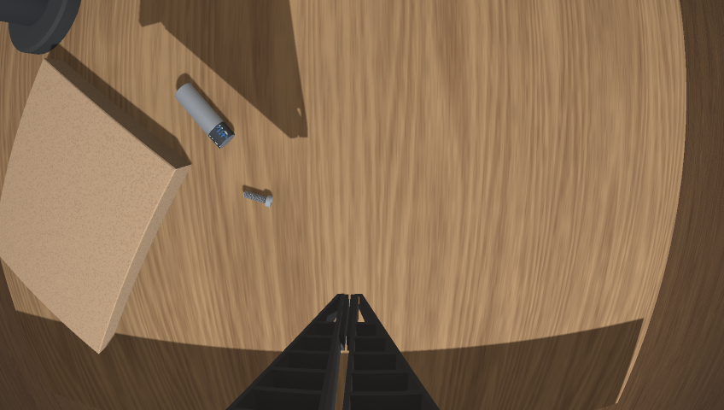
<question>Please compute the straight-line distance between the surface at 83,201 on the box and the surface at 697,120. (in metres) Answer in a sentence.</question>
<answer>Measured point to point, the surface at 83,201 on the box and the surface at 697,120 are 1.648 metres apart.</answer>
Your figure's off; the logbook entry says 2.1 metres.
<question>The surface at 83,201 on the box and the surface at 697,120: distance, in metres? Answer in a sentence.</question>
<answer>From the surface at 83,201 on the box to the surface at 697,120 it is 2.1 metres.</answer>
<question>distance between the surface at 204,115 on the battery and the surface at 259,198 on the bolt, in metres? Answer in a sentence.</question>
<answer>Measured in 3D, the distance from the surface at 204,115 on the battery to the surface at 259,198 on the bolt is 0.085 metres.</answer>
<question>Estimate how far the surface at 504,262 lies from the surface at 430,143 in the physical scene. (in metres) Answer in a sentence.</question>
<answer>The 3D distance between the surface at 430,143 and the surface at 504,262 comes to 0.137 metres.</answer>
